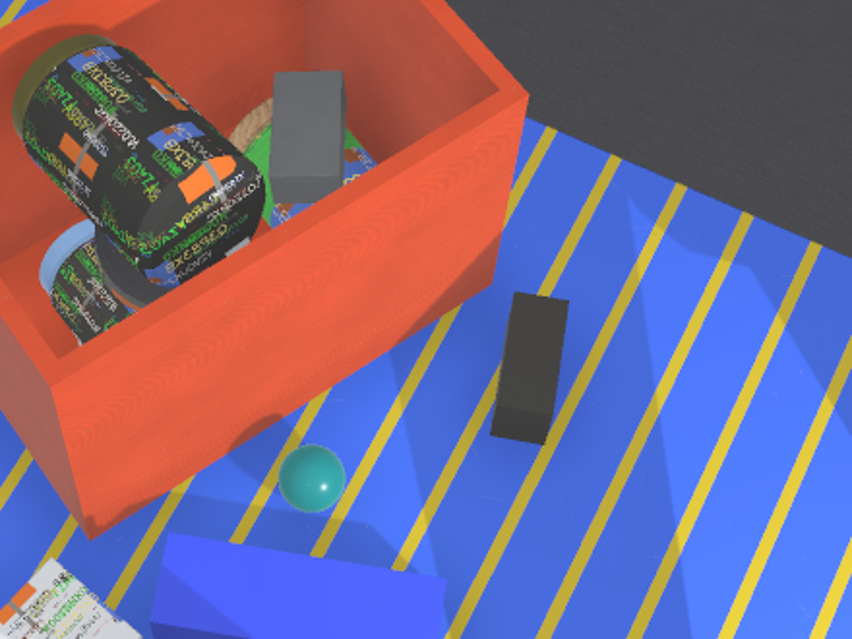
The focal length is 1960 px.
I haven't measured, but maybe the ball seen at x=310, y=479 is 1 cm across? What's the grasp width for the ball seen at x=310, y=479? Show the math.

Distance from the camera: about 114.1 cm
Edge pixels: (279, 479), (343, 479)
Size in pixels = 343 - 279 = 64 px
Physical size = distance from the camera * size in pixels / focal length = 114.1 * 64 / 1960 = 3.7 cm
